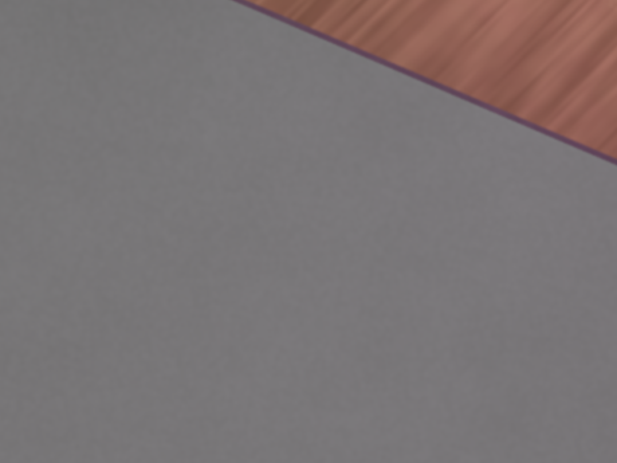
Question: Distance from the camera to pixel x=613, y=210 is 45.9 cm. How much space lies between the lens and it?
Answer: 45.9 cm

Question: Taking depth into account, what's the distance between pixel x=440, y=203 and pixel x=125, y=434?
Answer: around 4.4 cm

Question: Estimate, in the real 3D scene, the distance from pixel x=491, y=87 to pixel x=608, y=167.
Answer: around 8.7 cm

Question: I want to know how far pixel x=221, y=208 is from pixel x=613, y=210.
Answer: around 4.4 cm

